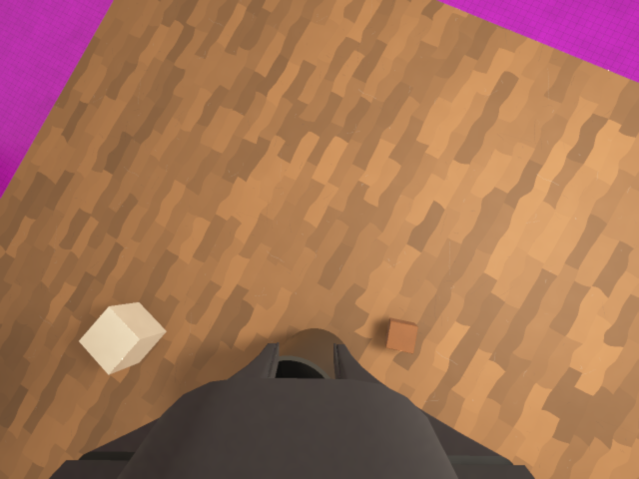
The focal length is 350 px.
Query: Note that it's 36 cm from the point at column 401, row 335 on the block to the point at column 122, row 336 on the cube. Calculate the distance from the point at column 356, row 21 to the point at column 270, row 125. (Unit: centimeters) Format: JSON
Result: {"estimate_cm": 19.7}
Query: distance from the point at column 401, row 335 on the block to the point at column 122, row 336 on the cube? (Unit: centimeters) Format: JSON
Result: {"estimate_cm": 36}
